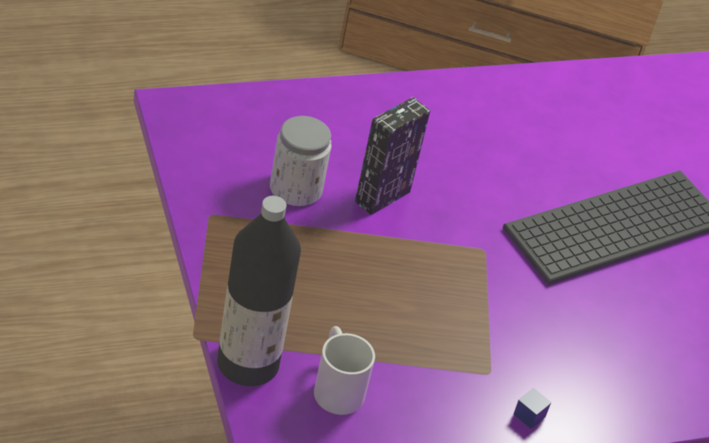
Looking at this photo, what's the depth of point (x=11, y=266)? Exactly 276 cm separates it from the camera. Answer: 276 cm
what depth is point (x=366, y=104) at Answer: roughly 208 cm
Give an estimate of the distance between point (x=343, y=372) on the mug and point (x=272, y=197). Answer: roughly 21 cm
